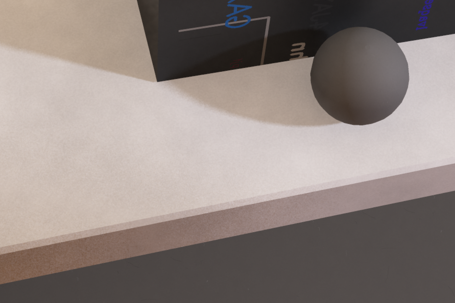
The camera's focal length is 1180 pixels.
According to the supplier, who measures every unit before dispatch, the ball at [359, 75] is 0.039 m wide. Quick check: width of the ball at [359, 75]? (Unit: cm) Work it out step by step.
True size ~ 3.9 cm (from the question)
There's nothing to calculate: the width is 3.9 cm.
